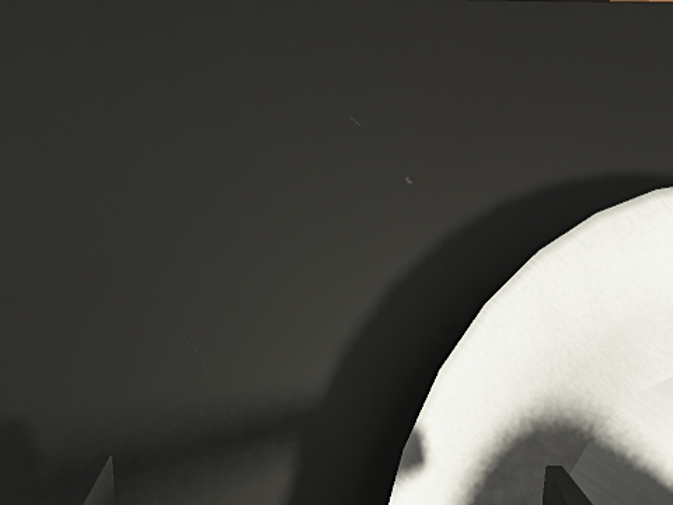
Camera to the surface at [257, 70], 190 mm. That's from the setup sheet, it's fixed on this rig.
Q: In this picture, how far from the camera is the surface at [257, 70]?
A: 190 mm from the camera.
